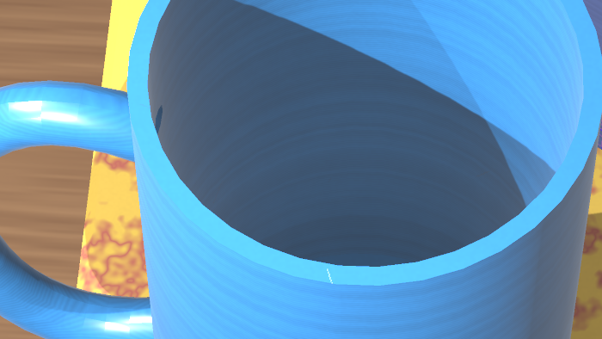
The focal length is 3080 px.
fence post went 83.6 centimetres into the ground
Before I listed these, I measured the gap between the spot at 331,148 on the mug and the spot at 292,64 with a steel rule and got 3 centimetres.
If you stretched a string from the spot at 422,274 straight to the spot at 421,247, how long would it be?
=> 12.1 centimetres
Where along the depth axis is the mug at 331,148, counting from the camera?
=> 52.6 centimetres.
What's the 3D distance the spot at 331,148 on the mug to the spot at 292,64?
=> I get 3 centimetres.
